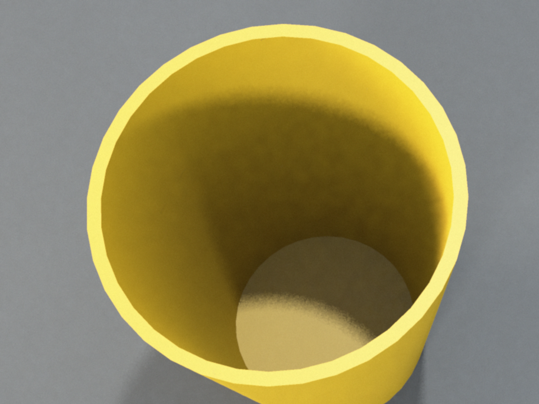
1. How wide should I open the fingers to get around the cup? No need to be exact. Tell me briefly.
It's about 8 cm across.
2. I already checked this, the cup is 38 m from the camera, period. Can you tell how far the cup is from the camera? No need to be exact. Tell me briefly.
I think there's been a mix-up: it looks like 38 cm, not 38 m.
